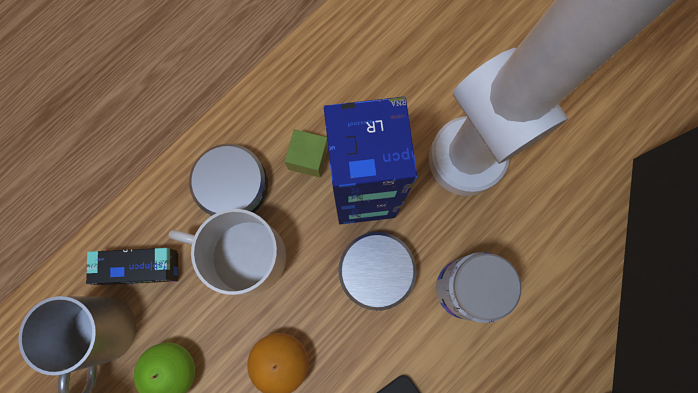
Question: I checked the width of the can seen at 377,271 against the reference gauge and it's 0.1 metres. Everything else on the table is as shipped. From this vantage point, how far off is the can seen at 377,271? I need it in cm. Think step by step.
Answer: True size ≈ 10.0 cm (your figure)
Opposite edges: (342, 253), (411, 288)
Size in pixels = √((411 − 342)² + (288 − 253)²) = 77 px
Focal length ≈ 570 px
Distance from the camera = focal length × true size ÷ size in pixels = 570 × 10.0 ÷ 77 = 74.0 cm
